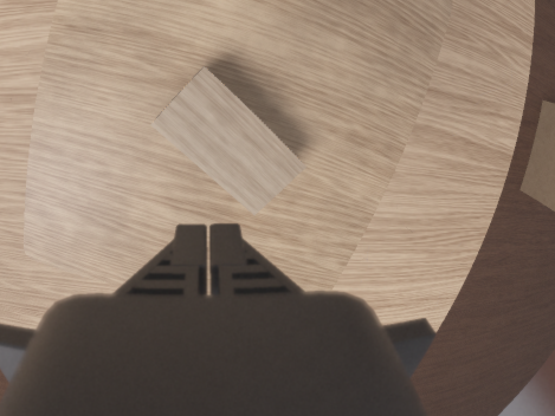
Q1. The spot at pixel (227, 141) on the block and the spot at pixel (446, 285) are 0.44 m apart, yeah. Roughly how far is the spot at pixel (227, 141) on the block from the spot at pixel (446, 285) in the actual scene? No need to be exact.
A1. 0.44 m

